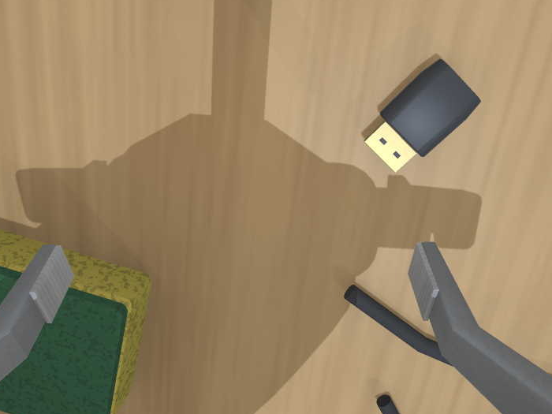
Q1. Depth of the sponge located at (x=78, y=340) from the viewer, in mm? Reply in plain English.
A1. 144 mm or so.

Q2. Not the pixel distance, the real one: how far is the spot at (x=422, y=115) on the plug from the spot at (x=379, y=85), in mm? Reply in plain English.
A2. Around 17 mm.

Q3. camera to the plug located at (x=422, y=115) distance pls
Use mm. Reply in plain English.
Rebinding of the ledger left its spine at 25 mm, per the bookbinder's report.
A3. It's about 126 mm away.

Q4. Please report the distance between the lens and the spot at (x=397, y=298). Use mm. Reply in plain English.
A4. Around 156 mm.

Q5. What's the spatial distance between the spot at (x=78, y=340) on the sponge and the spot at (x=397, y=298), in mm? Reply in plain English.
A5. 113 mm

